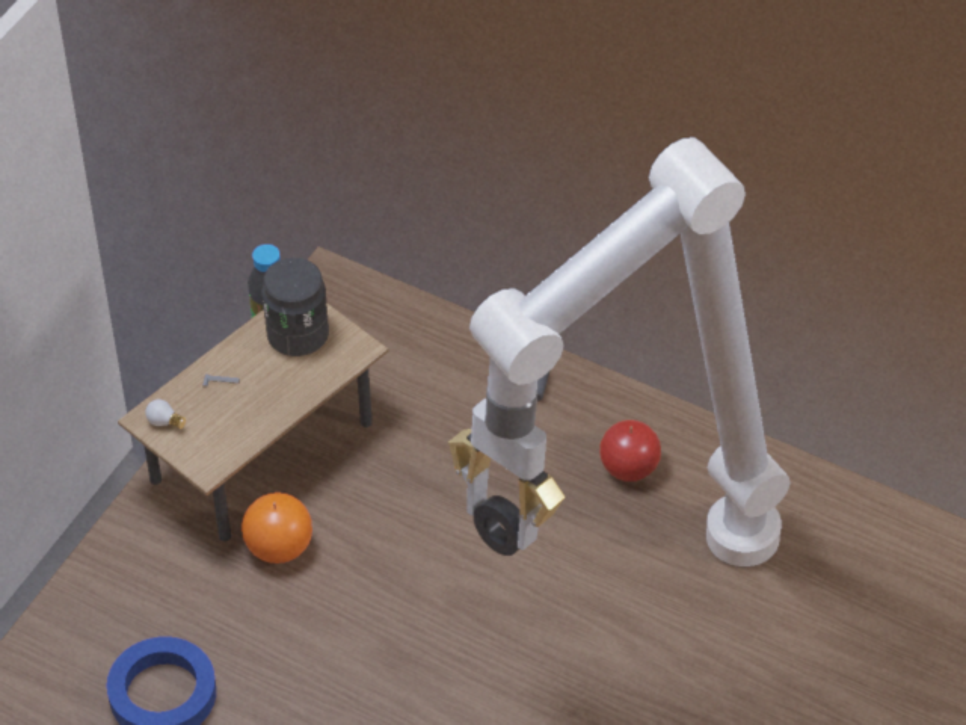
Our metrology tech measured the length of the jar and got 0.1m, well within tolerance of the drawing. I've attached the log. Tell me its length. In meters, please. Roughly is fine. 0.1
